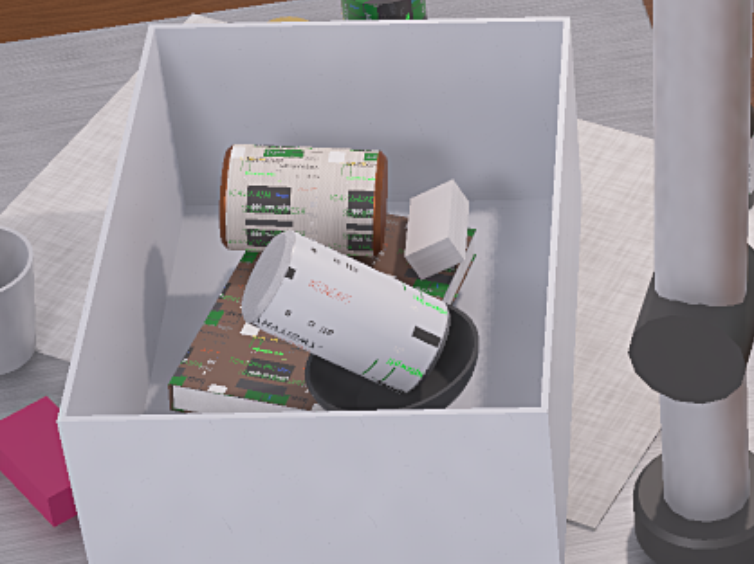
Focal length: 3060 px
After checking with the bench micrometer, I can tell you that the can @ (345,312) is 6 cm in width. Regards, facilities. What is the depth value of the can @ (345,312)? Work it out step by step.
Physical span ≈ 6.0 cm (given)
Opposite edges: (325, 357), (367, 267)
Span in the image = √((367 − 325)² + (357 − 267)²) = 99 px
Distance from the camera = focal length × physical span / span in the image = 3060 × 6.0 / 99 = 185.5 cm
